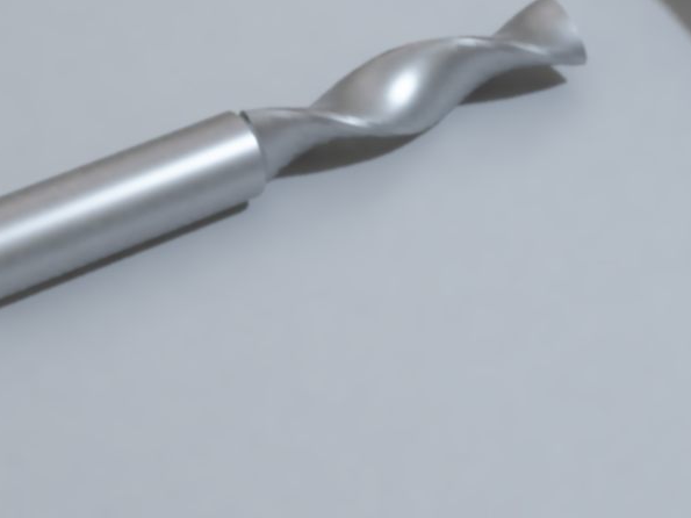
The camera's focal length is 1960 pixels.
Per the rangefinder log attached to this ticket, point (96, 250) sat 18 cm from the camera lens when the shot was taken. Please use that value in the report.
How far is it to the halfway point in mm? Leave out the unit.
90
